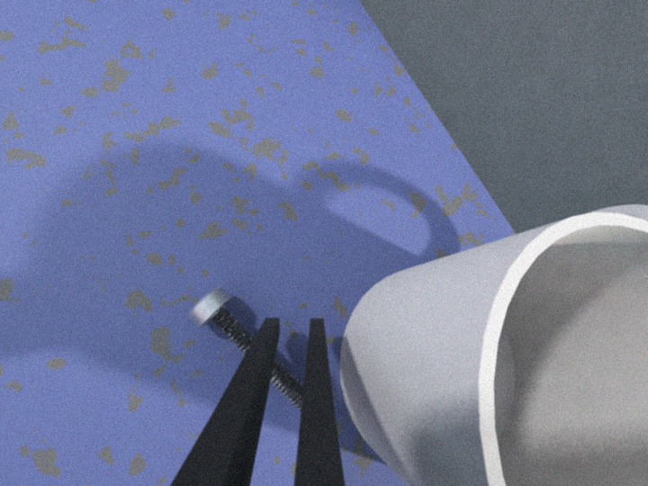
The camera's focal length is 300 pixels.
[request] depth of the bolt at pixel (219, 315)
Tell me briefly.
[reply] Approximately 109 millimetres.
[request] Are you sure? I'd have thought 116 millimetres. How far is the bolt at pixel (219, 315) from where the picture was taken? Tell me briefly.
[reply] Roughly 109 millimetres from the viewpoint.
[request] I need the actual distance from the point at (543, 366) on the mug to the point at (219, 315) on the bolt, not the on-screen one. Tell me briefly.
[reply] Somewhere around 133 millimetres.
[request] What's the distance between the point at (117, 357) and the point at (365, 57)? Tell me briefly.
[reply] ~183 millimetres
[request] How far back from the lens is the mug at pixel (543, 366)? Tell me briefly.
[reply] Somewhere near 127 millimetres.
